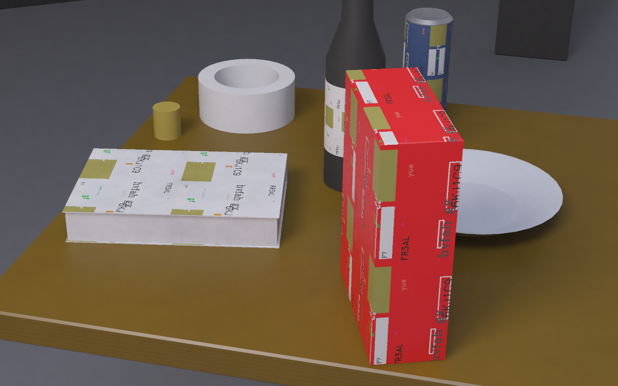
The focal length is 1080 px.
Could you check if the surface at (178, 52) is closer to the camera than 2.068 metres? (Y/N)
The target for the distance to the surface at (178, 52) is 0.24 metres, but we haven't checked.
N
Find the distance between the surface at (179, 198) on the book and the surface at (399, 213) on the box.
They're about 0.303 metres apart.
